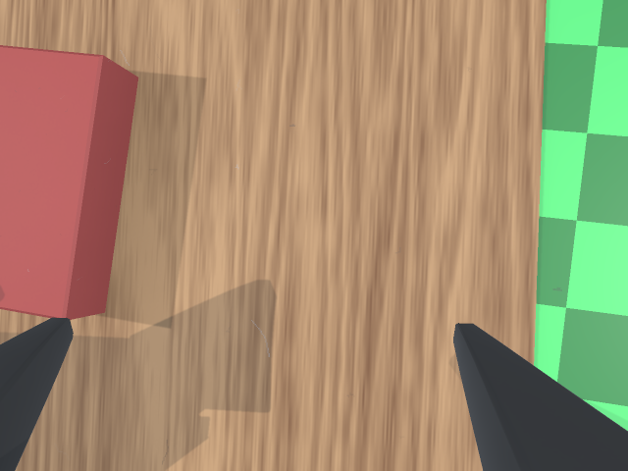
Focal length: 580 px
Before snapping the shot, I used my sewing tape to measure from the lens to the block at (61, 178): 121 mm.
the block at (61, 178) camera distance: 121 mm
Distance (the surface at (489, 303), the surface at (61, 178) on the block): 93 mm
